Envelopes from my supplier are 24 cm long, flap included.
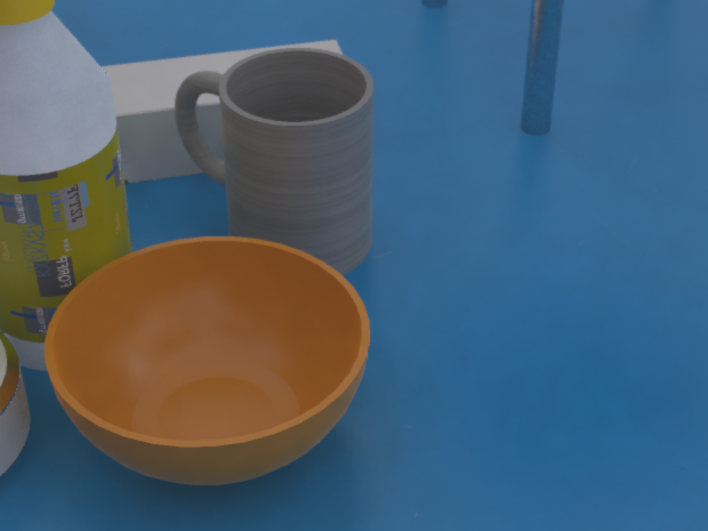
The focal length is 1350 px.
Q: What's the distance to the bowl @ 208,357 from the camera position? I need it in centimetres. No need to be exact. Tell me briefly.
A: 55 cm, roughly.
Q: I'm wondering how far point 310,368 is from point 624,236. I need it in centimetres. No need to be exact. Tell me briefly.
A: 18 cm
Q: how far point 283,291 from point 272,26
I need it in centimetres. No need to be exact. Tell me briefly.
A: approx 29 cm
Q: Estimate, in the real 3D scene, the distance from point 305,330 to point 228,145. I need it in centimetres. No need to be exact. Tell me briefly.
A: Just about 9 cm.
